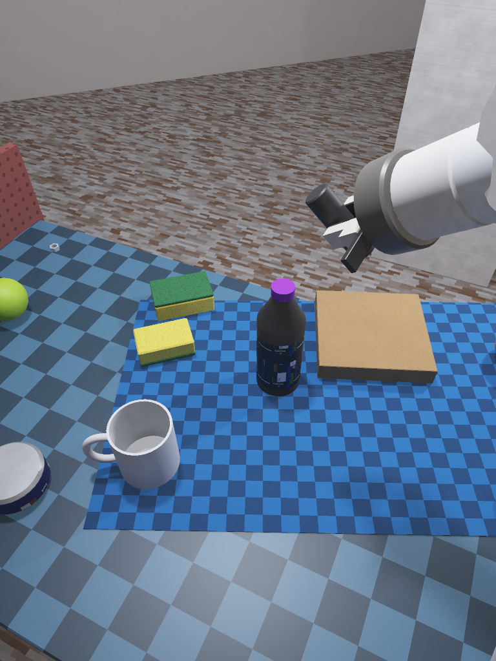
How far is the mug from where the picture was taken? 67.3 centimeters
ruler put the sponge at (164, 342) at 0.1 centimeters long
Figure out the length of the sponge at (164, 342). Roughly 8.5 centimeters. The 0.1 centimeters figure must have the wrong number or unit.
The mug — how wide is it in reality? 11 centimeters
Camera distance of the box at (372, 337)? 76.7 centimeters
